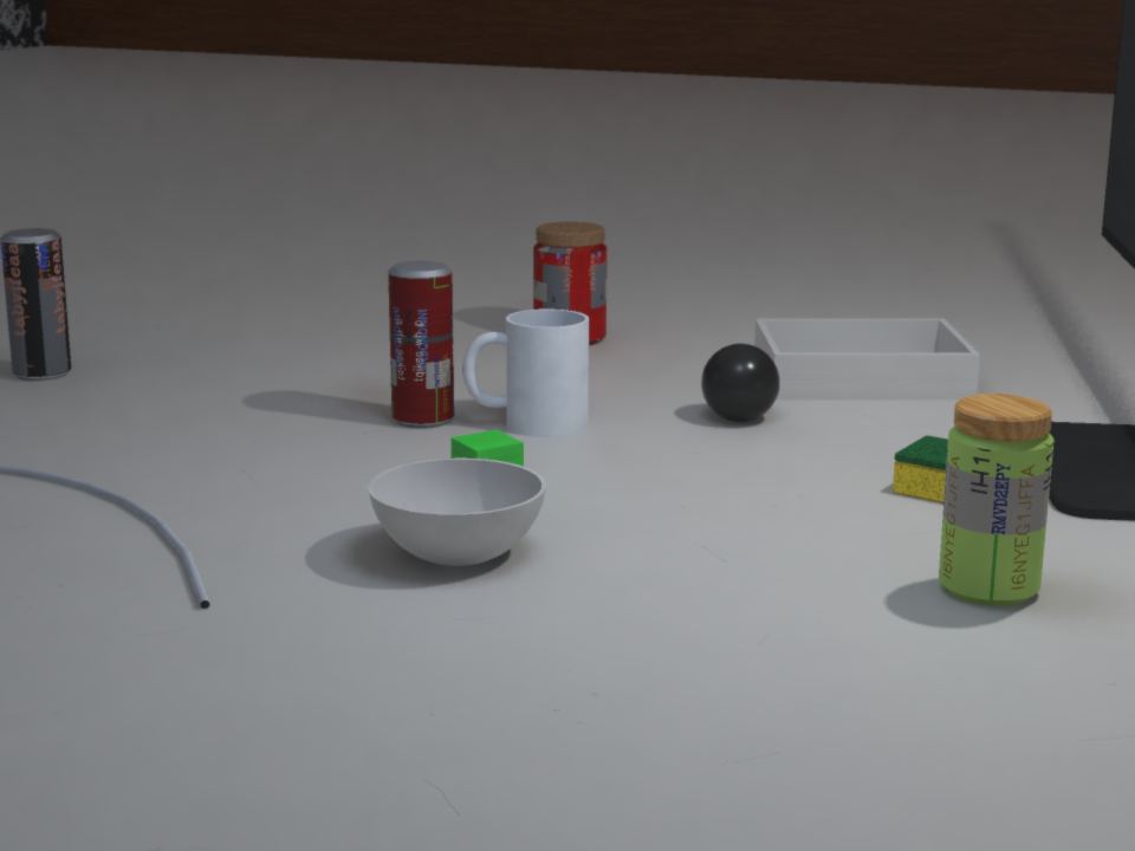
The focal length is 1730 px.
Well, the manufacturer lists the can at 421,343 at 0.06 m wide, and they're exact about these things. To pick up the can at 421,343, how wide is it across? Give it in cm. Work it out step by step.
Actual size = 6.0 cm (your figure)
So the width is 6.0 cm.
